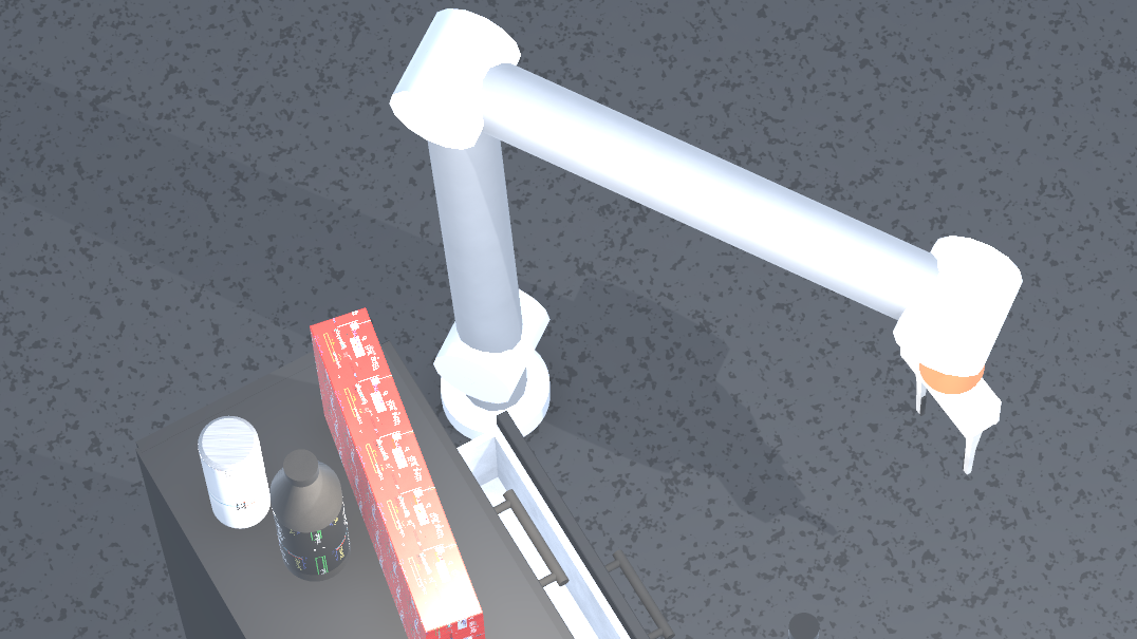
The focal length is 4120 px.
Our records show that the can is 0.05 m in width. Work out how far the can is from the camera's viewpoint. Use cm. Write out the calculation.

Actual span: about 5.0 cm (your figure)
Opposite edges: (205, 478), (263, 465)
Span in pixels = sqrt((263 - 205)^2 + (478 - 465)^2) = 59 px
Distance from the camera = focal length * actual span / span in pixels = 4120 * 5.0 / 59 = 349.2 cm
